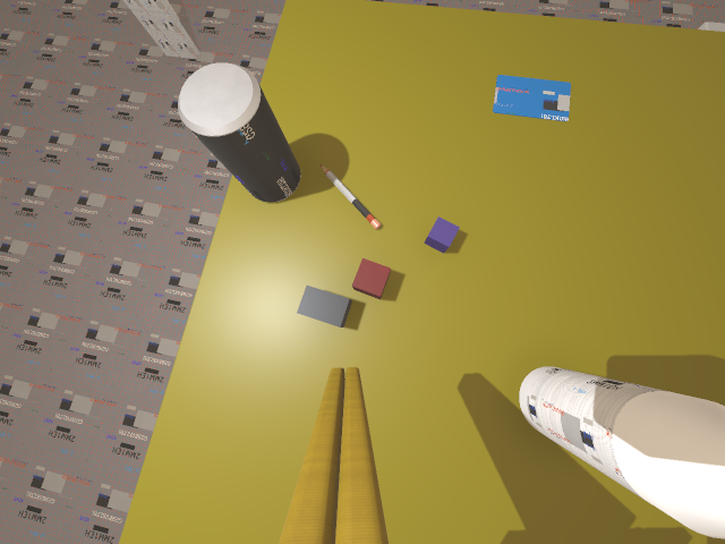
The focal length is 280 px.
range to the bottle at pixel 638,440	0.148 m.
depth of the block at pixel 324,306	0.27 m.
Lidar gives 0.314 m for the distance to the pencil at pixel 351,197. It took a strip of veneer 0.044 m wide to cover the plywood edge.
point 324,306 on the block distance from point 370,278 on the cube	0.053 m.
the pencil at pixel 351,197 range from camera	0.314 m.
